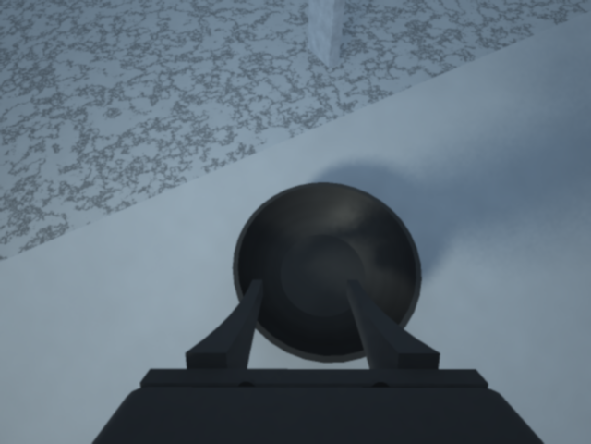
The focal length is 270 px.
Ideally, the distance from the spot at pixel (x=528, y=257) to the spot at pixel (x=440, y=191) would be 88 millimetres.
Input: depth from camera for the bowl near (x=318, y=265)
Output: approximately 181 millimetres
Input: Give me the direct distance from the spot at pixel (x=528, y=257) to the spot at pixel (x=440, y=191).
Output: approximately 72 millimetres
